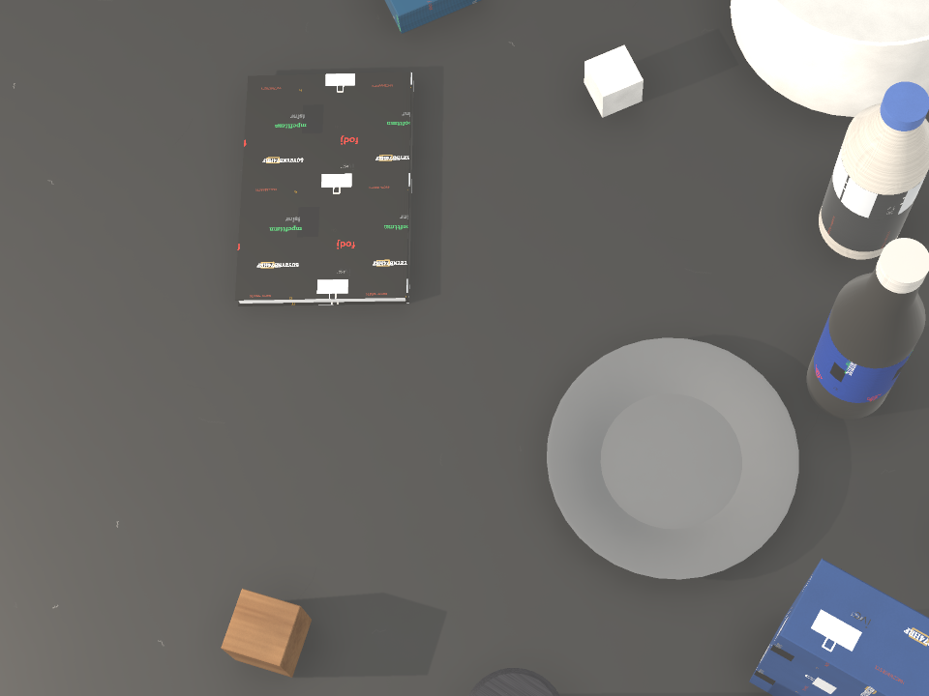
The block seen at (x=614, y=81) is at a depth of 1.288 metres.
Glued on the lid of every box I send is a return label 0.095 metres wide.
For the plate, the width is 0.181 metres.
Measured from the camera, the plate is 1.215 metres away.
